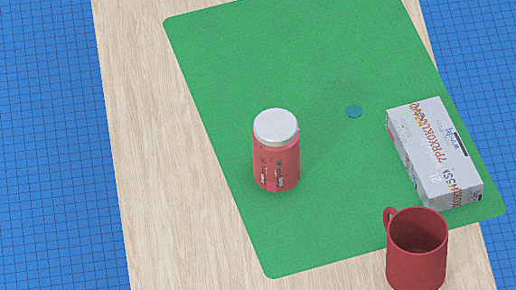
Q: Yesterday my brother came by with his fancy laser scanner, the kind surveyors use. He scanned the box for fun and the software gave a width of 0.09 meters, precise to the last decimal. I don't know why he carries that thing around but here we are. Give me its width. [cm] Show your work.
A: Actual size = 9.0 cm (your figure)
There's nothing to calculate: the width is 9.0 cm.
